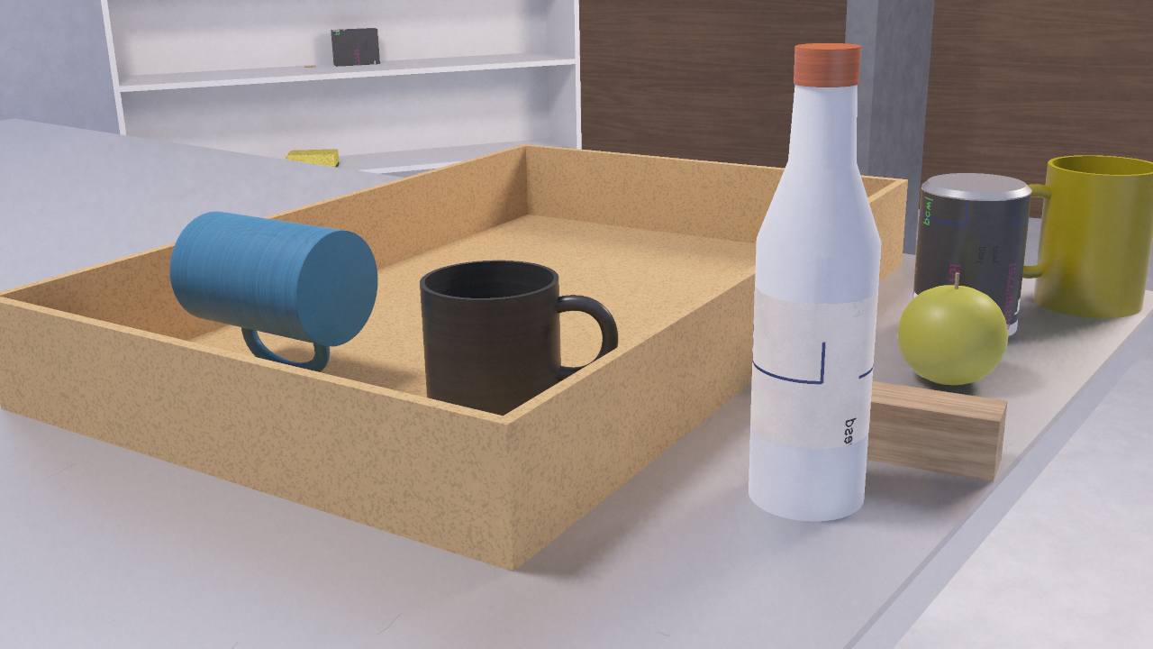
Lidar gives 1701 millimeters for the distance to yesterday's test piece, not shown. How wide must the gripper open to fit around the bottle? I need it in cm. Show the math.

Distance from the camera ≈ 56.3 cm
Endpoints: (755, 279), (877, 284)
Apparent size = √((877 - 755)² + (284 - 279)²) = 122 px
Focal length ≈ 1170 px
Actual size = distance from the camera · apparent size / focal length = 56.3 · 122 / 1170 = 5.9 cm
